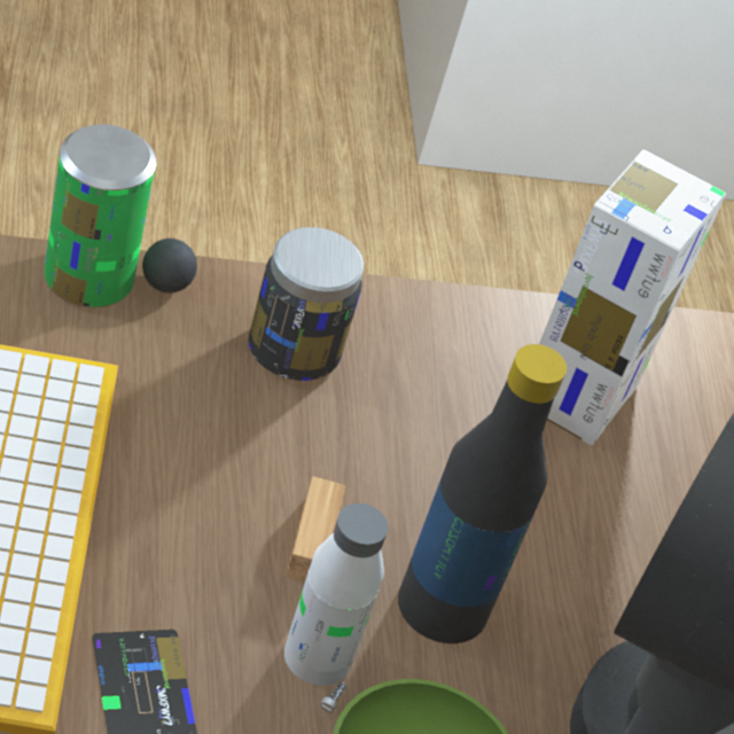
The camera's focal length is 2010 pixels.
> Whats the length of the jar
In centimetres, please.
Roughly 10.7cm
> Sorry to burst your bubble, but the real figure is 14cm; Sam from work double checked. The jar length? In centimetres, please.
14cm
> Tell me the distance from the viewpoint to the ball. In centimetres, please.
Roughly 187.5cm
